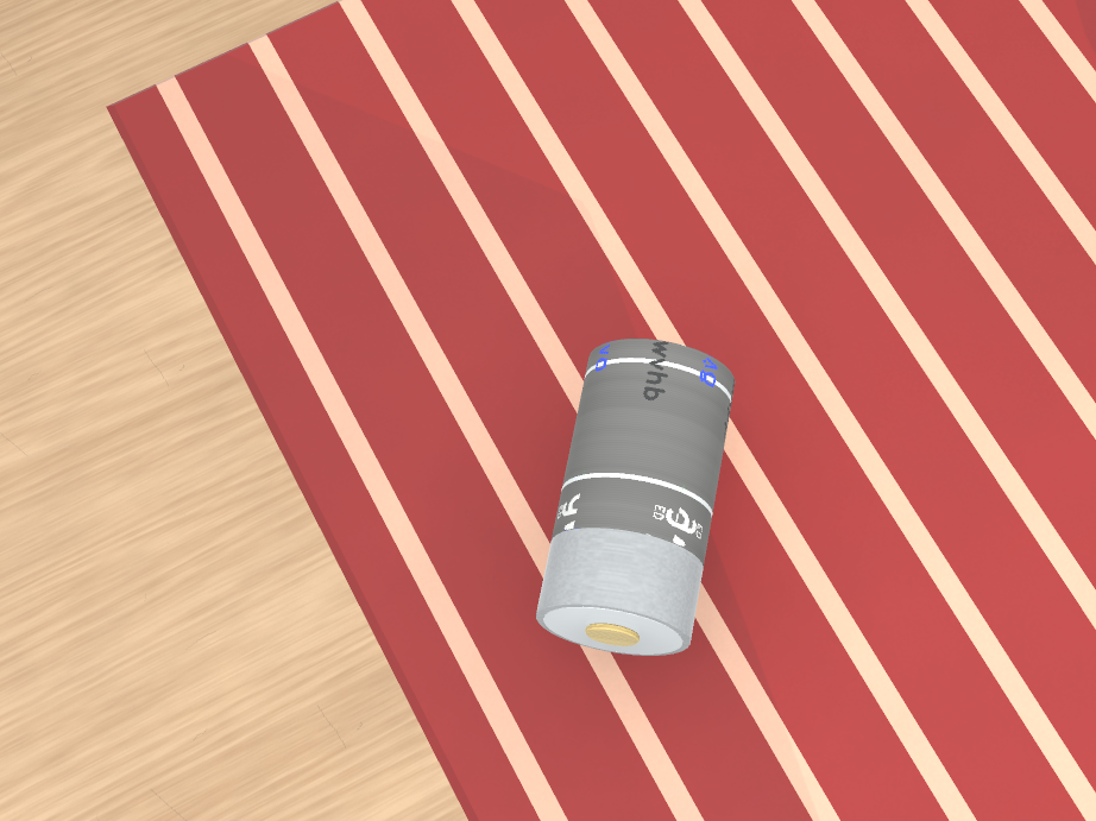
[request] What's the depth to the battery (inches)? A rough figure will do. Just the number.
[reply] 17
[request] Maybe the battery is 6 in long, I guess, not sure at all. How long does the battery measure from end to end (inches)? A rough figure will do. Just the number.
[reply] 3
